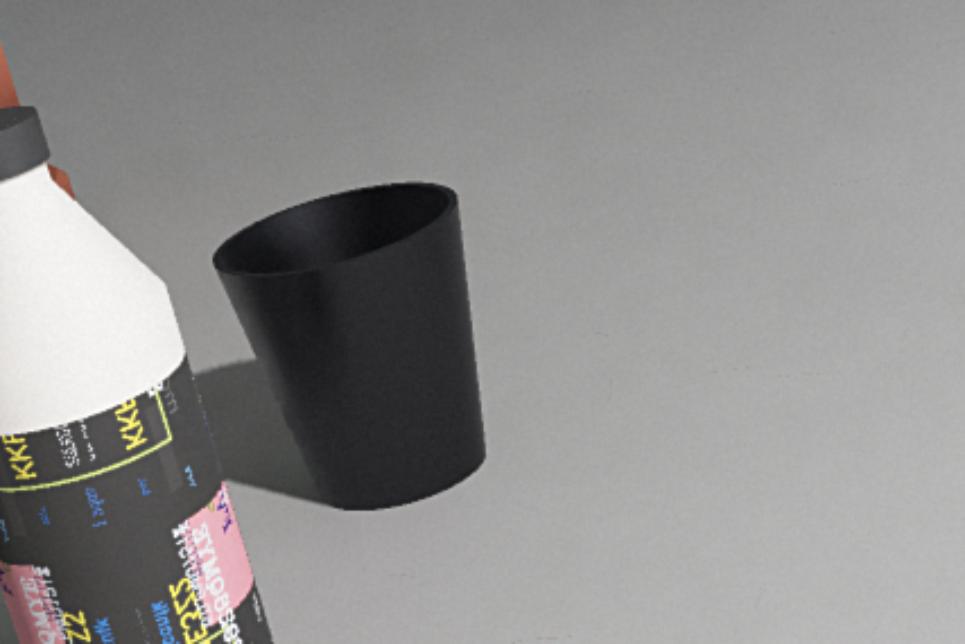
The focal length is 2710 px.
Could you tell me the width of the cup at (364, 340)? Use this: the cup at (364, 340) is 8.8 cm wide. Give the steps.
Physical span = 8.8 cm (given)
There's nothing to calculate: the width is 8.8 cm.
